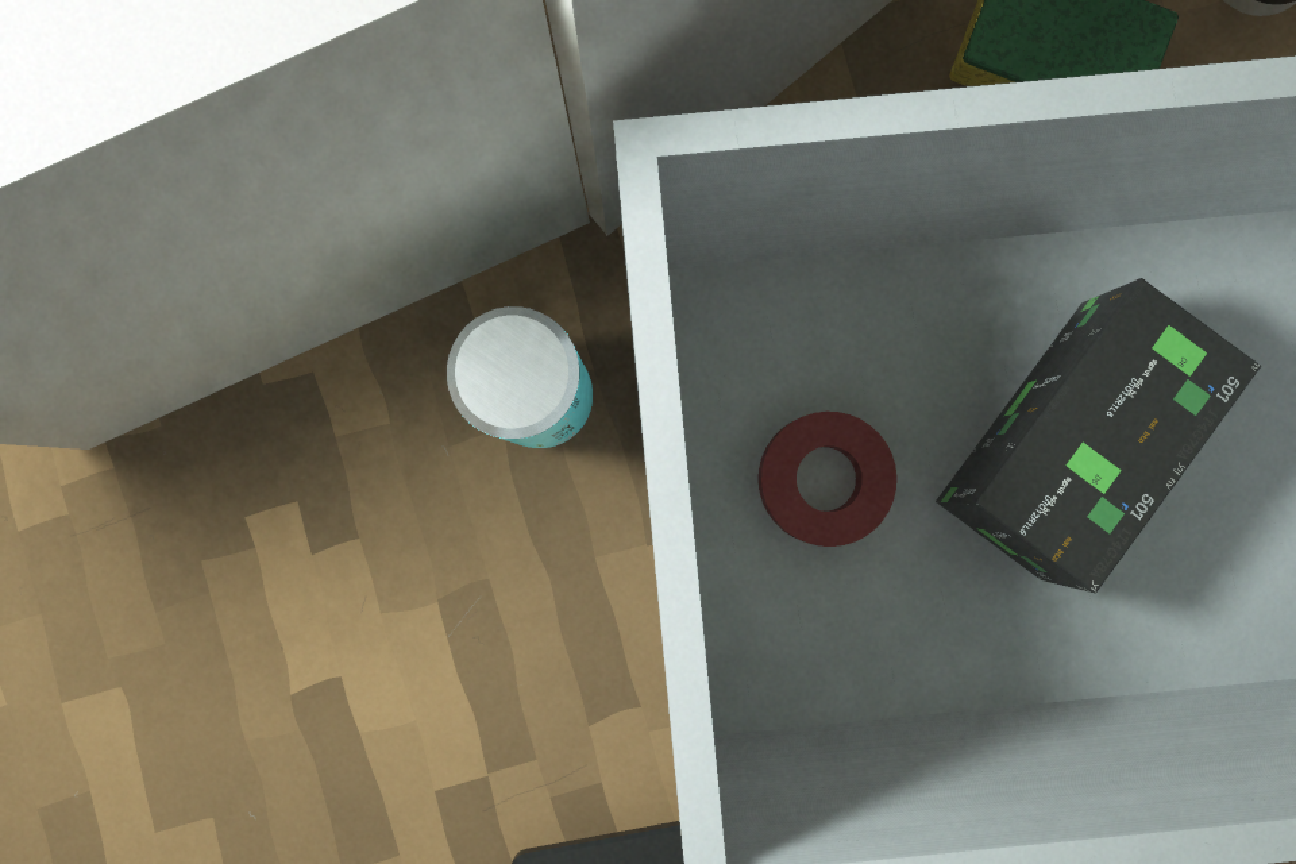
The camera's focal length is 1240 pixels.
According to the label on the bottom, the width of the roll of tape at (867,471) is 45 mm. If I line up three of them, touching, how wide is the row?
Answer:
That would be 135 mm.
